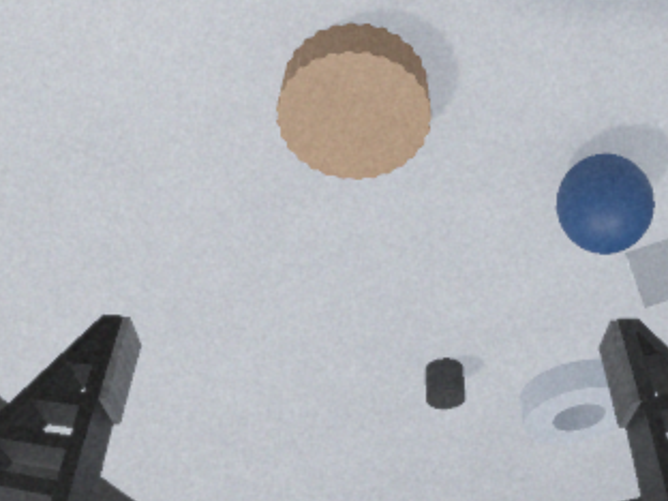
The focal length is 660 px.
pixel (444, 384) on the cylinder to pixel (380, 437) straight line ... 0.1m
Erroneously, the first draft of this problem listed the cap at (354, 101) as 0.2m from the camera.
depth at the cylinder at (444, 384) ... 0.34m
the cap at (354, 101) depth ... 0.22m
